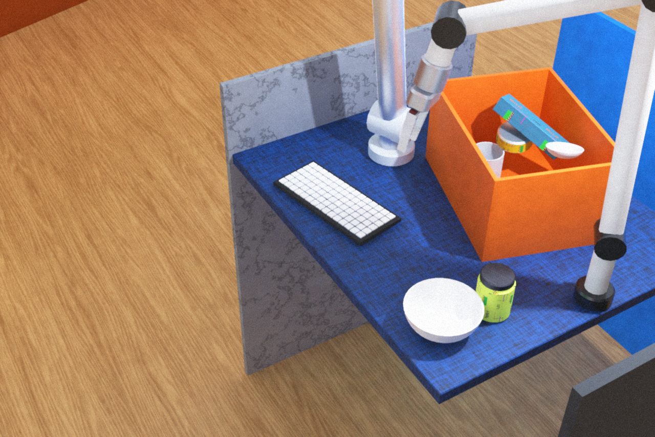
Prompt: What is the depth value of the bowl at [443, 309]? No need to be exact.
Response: 173cm

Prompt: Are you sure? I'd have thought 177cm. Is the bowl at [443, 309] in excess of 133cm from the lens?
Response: yep

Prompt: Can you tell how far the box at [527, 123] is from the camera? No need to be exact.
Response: 196cm

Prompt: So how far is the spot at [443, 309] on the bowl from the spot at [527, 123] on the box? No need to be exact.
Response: 52cm

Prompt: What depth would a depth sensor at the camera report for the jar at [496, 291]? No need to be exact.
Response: 166cm

